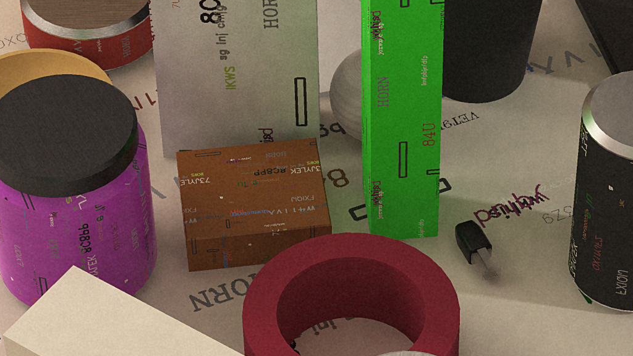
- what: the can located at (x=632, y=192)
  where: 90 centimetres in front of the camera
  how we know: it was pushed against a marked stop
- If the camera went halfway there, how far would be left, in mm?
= 450
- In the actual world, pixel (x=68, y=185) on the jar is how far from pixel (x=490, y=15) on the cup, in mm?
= 215
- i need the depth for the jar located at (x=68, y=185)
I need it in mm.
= 902
